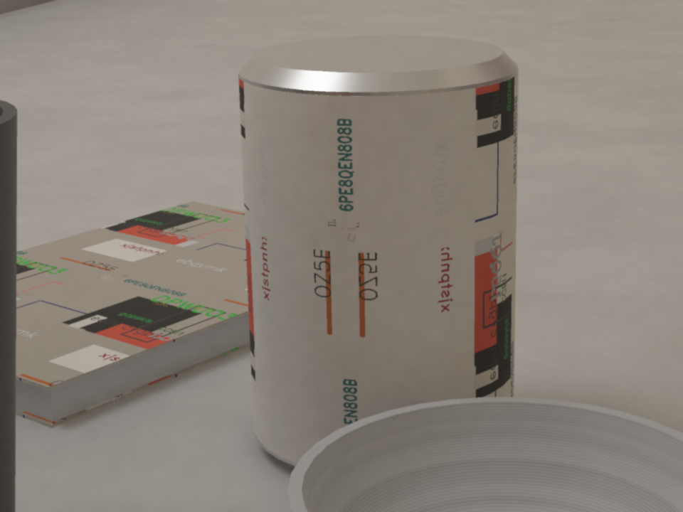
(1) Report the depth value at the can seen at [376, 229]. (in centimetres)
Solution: Approximately 35.1 centimeters.
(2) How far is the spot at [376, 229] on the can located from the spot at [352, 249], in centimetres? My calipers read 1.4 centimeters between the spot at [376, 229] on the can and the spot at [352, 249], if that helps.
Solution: 1.4 centimeters.
